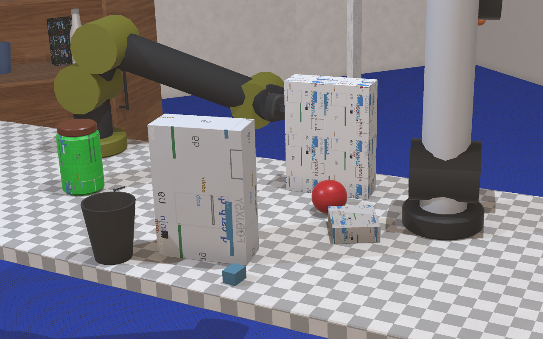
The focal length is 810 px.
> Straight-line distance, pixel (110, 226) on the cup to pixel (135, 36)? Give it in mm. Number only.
605
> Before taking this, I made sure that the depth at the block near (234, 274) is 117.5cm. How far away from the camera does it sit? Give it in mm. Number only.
1175
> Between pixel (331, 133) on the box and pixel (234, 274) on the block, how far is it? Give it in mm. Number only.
396
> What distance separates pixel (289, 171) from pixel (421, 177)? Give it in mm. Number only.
306
